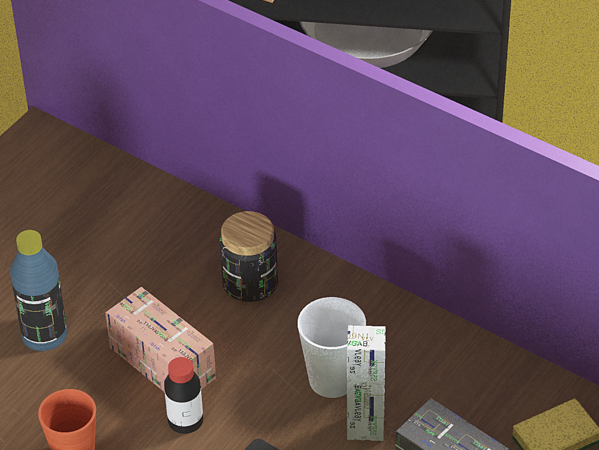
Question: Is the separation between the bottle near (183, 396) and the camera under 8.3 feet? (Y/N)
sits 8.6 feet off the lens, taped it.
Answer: N

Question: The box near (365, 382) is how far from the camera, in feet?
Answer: 8.5 feet

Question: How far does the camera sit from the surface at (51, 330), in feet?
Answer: 9 feet

